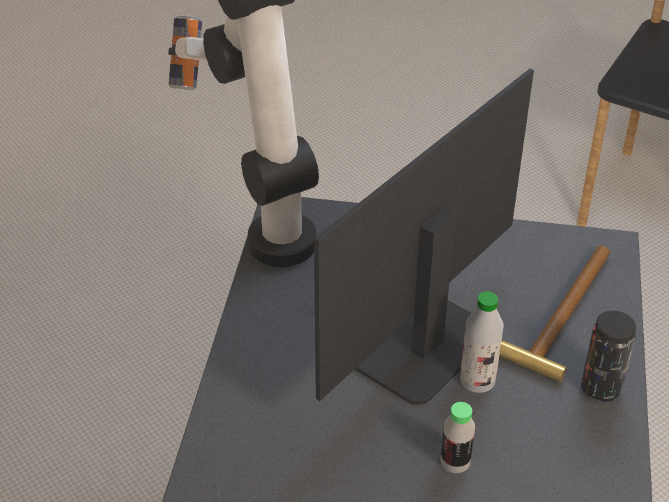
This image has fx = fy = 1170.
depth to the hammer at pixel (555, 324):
1.9 metres.
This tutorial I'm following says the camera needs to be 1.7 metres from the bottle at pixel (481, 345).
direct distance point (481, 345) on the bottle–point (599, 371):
0.2 metres.
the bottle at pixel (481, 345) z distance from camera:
1.8 metres.
